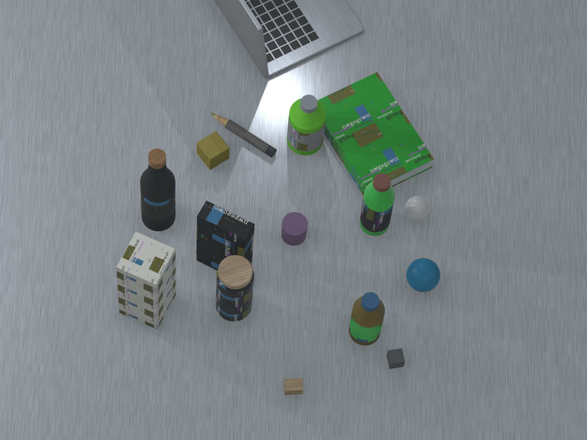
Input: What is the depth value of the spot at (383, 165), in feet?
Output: 12.7ft
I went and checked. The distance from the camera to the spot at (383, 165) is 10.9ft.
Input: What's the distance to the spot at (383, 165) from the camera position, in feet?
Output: 10.9ft
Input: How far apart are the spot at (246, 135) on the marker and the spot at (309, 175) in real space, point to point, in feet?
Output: 0.4ft
